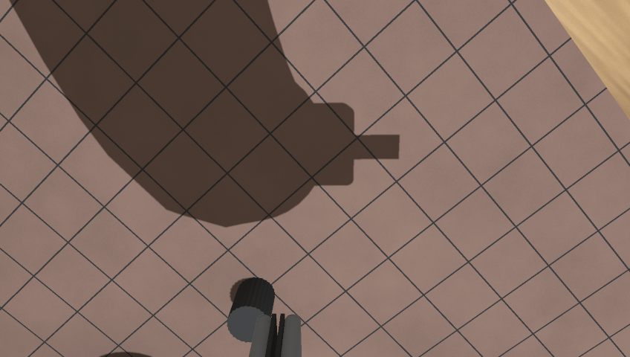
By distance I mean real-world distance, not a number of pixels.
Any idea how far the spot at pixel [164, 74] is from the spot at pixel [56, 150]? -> Around 7.6 cm.
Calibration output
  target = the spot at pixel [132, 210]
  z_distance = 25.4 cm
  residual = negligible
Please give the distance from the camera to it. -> 25.4 cm.
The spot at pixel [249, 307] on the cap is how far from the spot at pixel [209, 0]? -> Around 16 cm.
